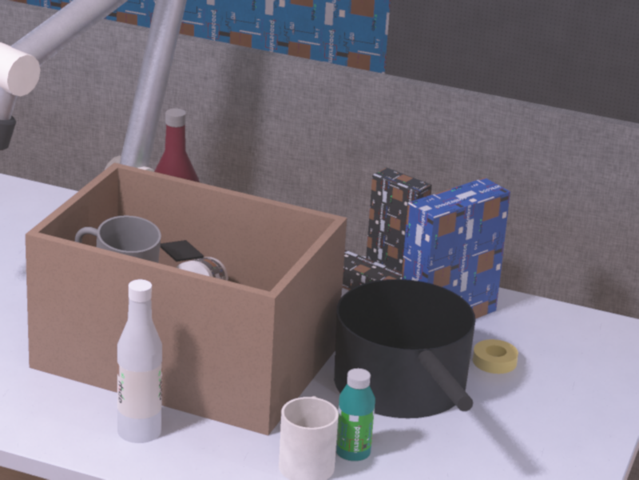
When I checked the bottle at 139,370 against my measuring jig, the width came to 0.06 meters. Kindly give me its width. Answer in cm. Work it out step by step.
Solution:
Actual size ≈ 6.0 cm, as given
Answer: 6.0 cm
